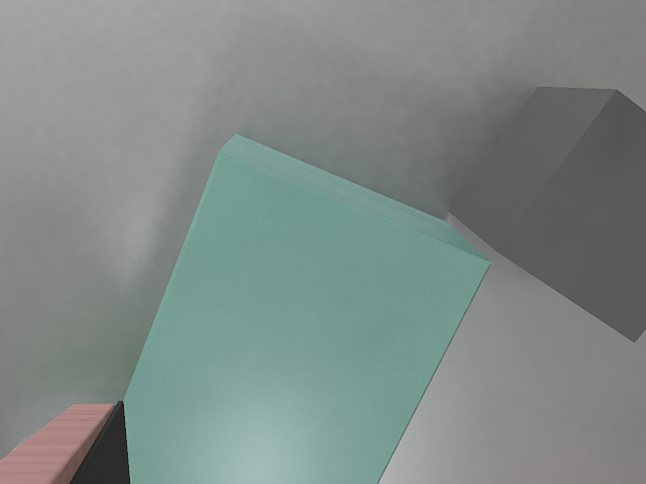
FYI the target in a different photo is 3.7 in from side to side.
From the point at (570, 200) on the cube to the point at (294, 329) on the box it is 2.7 in.
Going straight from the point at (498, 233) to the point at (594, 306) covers 1.1 in.
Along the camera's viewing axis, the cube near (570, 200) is 5.3 in out.
